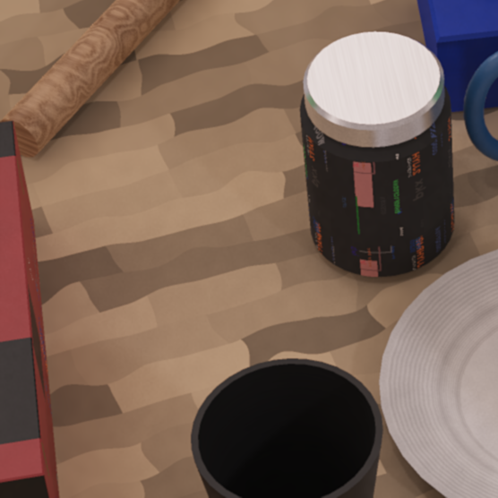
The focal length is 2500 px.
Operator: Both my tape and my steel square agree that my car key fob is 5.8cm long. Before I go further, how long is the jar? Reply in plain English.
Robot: About 11.9cm, I think.
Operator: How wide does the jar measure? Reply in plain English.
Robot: Looks like 6.9cm.
